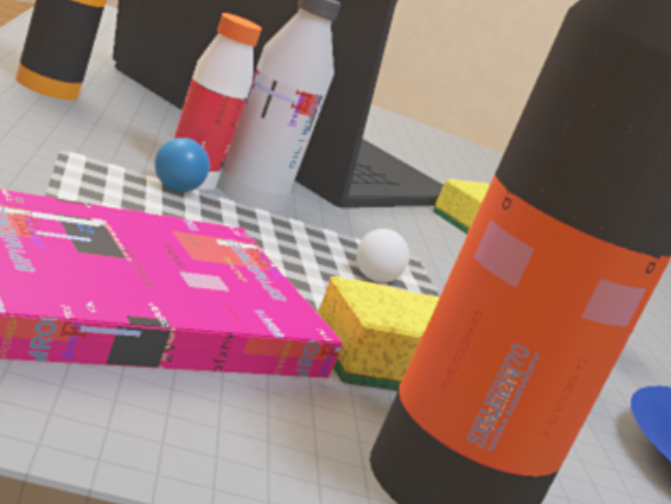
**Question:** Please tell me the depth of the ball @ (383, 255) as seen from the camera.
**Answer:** 701mm

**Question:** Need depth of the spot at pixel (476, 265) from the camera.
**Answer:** 432mm

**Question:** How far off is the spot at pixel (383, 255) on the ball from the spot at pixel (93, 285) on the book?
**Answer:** 255mm

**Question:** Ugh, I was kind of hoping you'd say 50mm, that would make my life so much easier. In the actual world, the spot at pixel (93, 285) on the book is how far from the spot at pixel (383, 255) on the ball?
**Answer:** 255mm

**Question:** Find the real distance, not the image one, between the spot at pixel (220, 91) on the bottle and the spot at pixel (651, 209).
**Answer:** 420mm

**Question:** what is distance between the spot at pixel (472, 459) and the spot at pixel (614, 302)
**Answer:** 95mm

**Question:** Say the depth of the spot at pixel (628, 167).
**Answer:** 390mm

